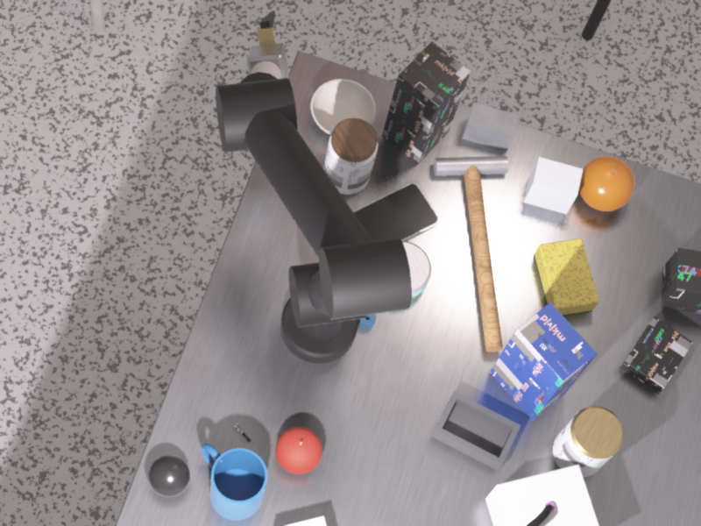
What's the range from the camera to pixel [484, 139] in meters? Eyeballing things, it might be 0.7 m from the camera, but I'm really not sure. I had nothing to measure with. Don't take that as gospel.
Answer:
2.2 m.
